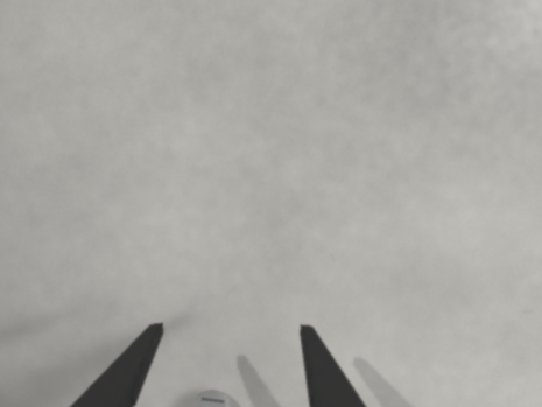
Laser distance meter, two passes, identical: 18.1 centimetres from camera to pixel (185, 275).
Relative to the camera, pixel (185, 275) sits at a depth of 18.1 centimetres.
